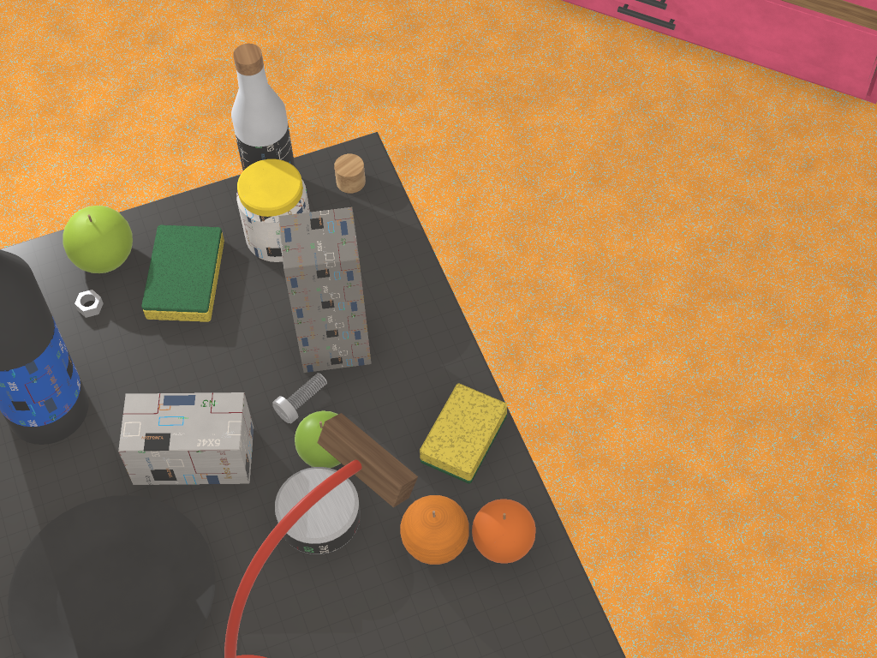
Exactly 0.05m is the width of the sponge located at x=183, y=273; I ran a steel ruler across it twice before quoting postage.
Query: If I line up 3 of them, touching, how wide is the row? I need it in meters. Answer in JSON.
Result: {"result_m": 0.15}
